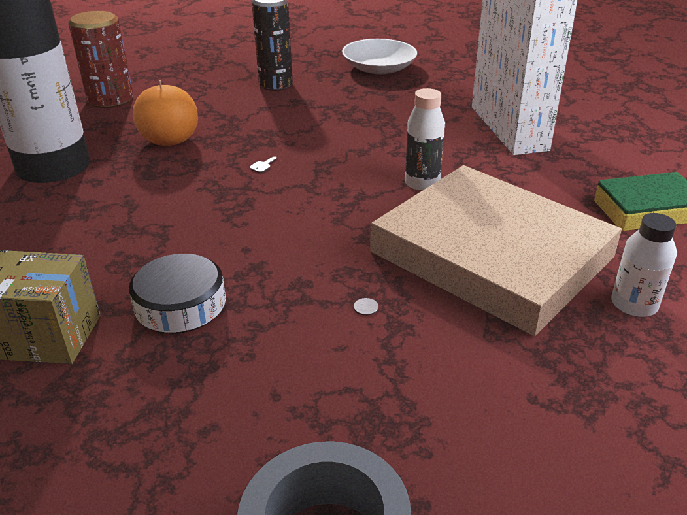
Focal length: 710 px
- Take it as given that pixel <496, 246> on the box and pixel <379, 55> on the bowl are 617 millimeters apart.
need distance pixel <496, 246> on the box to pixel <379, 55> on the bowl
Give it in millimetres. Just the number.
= 617
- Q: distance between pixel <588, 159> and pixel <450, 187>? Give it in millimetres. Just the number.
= 250
